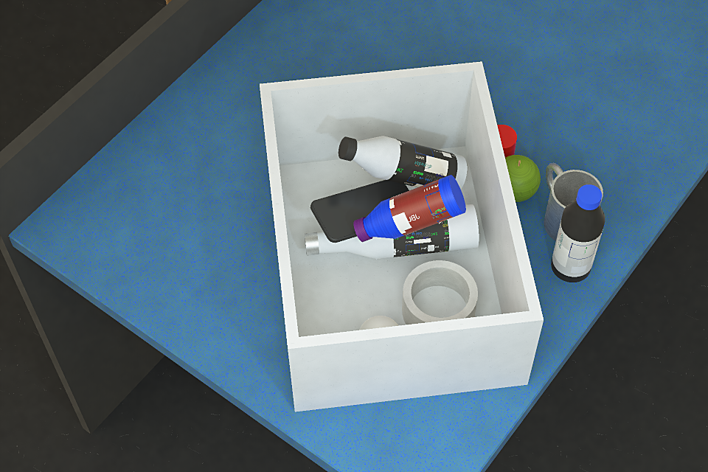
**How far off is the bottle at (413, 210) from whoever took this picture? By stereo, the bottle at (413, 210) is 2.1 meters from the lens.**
2.1 meters

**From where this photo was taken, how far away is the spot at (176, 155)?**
roughly 2.43 meters

